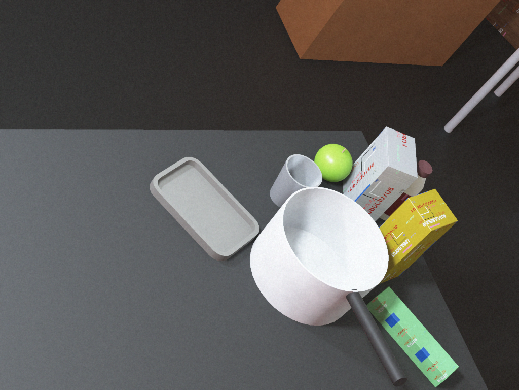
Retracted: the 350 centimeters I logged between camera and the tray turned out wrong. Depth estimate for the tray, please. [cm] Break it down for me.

Real span ≈ 18.2 cm
Opposite edges: (167, 168), (242, 247)
Apparent span = √((242 − 167)² + (247 − 168)²) = 109 px
Focal length ≈ 1060 px
Distance from the camera = focal length × real span / apparent span = 1060 × 18.2 / 109 = 177.0 cm
